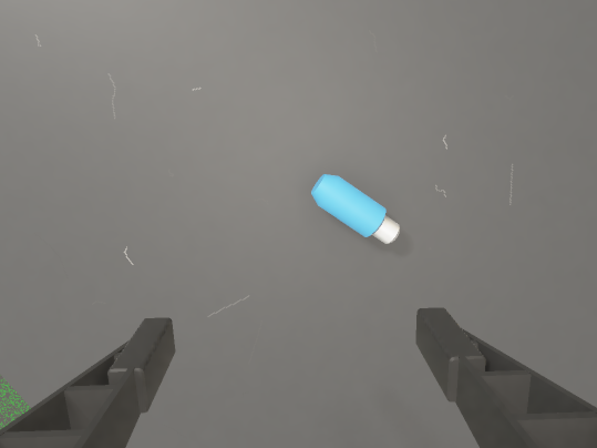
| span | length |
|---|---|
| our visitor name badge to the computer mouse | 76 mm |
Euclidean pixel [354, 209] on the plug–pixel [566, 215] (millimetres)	131
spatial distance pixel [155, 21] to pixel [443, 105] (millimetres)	162
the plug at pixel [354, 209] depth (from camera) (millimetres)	220
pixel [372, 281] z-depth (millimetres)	251
